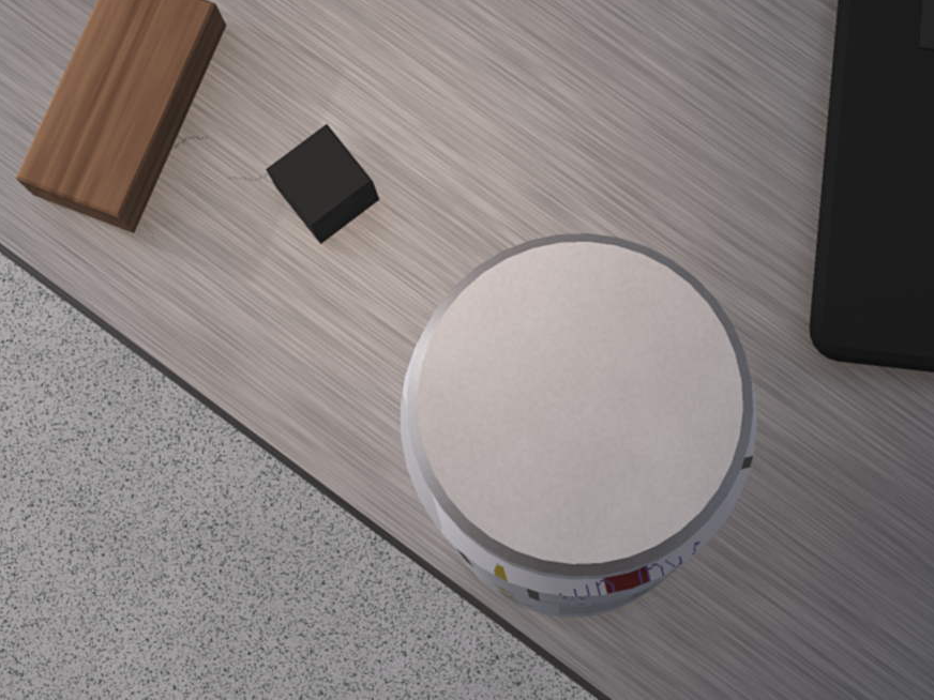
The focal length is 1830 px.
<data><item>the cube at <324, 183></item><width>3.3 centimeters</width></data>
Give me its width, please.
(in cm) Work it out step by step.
Actual size = 3.3 cm (your figure)
Answer: 3.3 cm
